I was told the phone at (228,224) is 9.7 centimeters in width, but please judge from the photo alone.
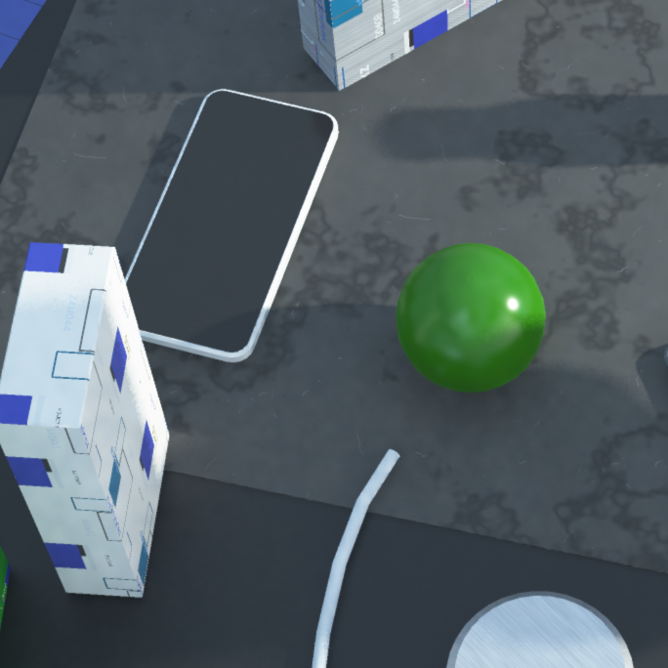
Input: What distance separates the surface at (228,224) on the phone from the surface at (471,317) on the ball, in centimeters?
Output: Estimated: 16.9 centimeters.
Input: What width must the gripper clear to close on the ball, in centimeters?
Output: Approximately 7.1 centimeters.
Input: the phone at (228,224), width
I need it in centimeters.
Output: Around 7.7 centimeters across.
